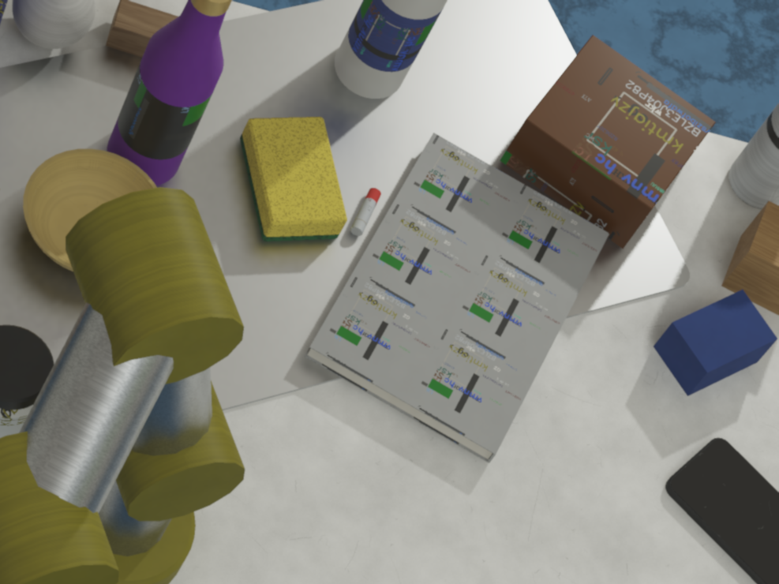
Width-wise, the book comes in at 0.17 meters.
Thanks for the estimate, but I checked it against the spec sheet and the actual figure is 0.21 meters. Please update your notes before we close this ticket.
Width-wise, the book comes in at 0.21 meters.
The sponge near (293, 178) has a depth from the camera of 2.91 meters.
